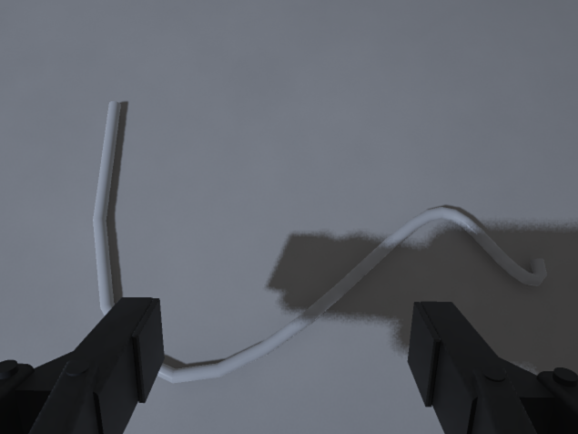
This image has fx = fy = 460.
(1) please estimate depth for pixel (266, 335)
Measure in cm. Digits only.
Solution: 18.8
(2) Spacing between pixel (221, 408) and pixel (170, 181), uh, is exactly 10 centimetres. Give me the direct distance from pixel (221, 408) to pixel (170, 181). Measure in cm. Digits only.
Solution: 10
